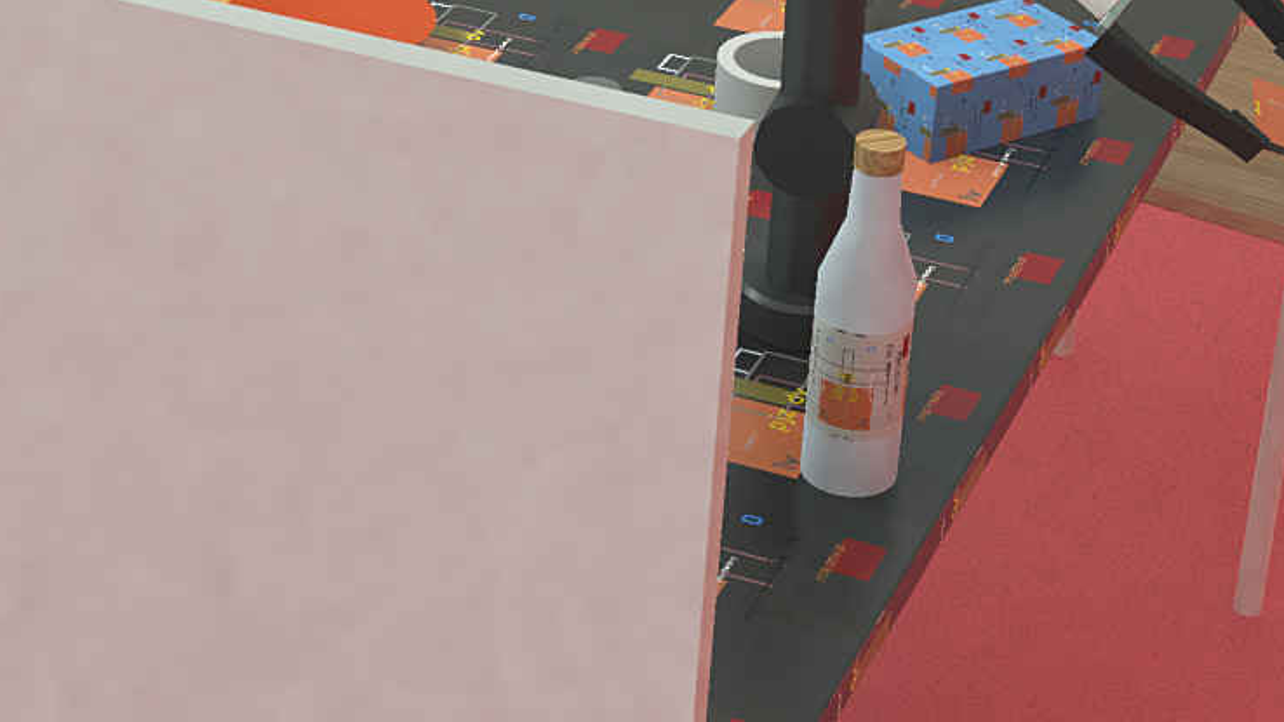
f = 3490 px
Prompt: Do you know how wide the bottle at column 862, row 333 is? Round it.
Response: Approximately 6 cm

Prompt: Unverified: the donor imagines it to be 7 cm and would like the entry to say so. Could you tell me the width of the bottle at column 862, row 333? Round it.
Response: Approximately 6 cm

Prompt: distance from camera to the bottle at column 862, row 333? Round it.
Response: Approximately 210 cm

